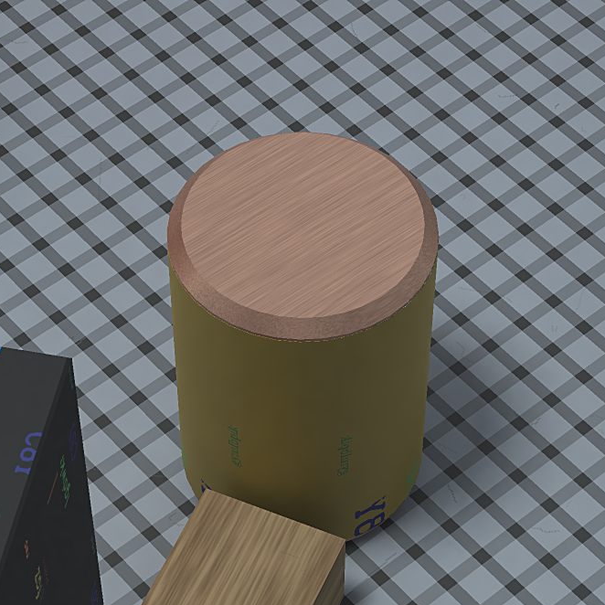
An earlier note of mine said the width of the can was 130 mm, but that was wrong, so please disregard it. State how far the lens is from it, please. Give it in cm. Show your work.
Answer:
True size ≈ 7.2 cm
Opposite edges: (173, 324), (430, 344)
Size in the image = √((430 − 173)² + (344 − 324)²) = 258 px
Focal length ≈ 2280 px
Distance = focal length × true size ÷ size in the image = 2280 × 7.2 ÷ 258 = 63.6 cm
